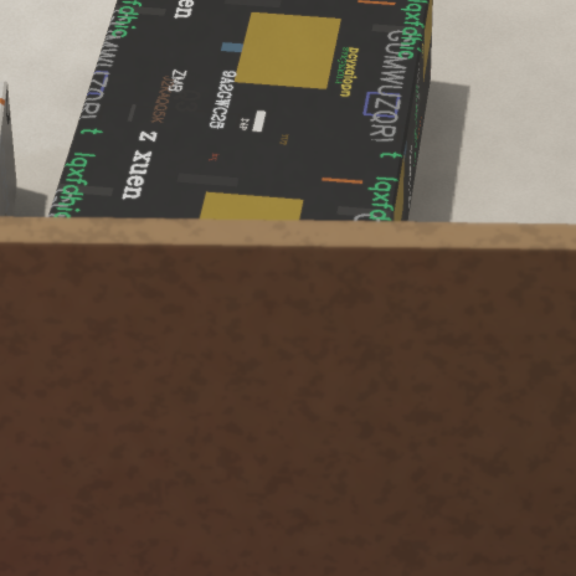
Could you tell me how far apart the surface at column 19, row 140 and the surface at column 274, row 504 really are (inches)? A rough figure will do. 14 in
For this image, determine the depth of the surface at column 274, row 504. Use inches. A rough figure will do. 18 in
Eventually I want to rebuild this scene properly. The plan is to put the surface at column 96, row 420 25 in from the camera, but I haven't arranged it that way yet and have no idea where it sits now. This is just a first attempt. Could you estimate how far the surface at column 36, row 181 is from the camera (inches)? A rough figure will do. 30 in
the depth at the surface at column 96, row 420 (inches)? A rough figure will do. 17 in
